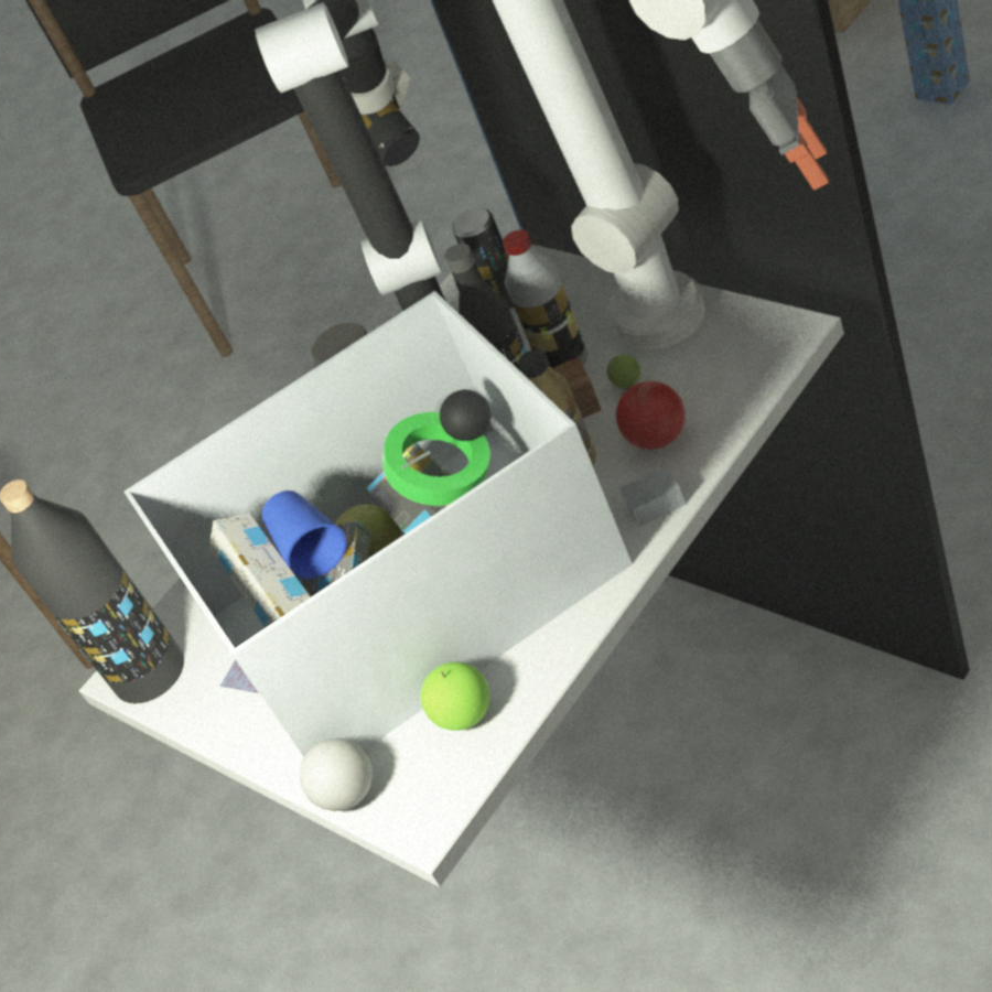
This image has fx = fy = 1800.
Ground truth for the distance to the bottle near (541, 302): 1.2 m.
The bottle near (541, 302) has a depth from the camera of 1.2 m.
